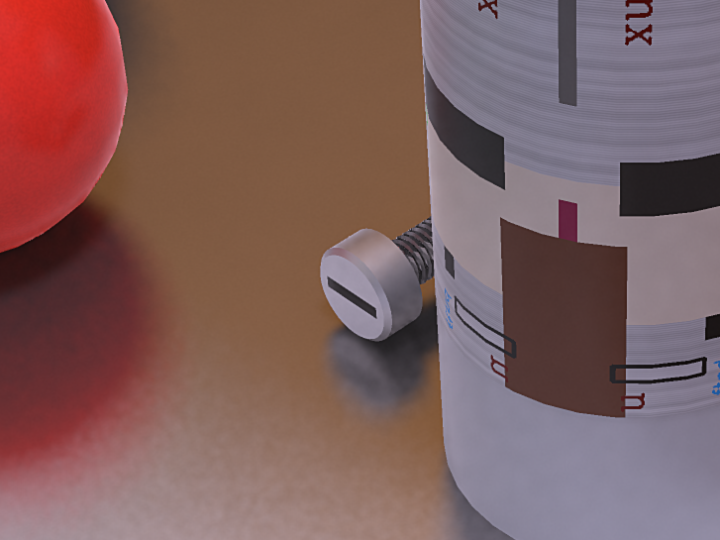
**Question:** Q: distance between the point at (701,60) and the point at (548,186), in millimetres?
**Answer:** 37 millimetres.

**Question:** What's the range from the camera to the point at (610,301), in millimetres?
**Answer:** 416 millimetres.

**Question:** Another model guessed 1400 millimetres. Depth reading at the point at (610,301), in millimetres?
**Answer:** 416 millimetres.

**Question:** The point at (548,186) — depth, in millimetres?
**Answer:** 405 millimetres.

